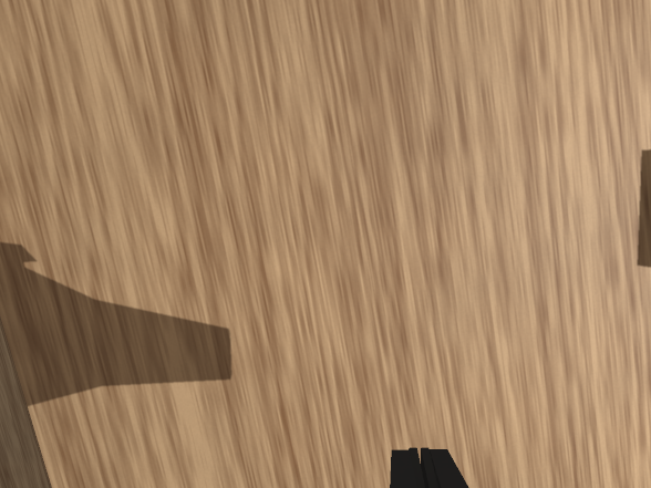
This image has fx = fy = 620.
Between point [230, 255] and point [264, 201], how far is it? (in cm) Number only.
1.9

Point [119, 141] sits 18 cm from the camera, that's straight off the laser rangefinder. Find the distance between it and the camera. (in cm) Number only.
18

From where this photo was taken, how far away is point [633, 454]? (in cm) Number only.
19.7

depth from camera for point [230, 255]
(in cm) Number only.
18.6

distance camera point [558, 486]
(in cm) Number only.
20

